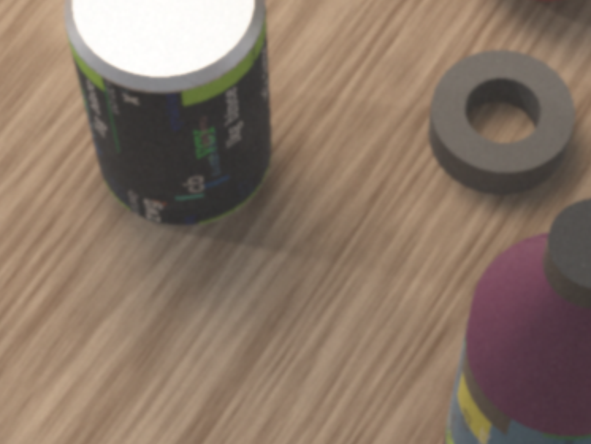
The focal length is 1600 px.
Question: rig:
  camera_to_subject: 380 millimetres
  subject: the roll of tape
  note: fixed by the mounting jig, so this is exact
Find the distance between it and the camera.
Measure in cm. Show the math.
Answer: Depth ≈ 38.0 cm (given)
There's nothing to calculate: the depth is 38.0 cm.
